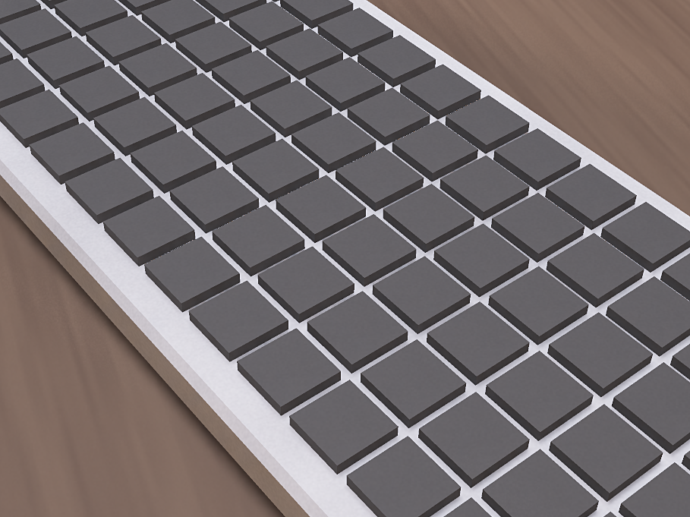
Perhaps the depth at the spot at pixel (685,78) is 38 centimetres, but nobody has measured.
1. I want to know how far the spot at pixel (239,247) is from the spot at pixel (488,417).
7.5 centimetres
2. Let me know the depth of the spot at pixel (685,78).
36.3 centimetres
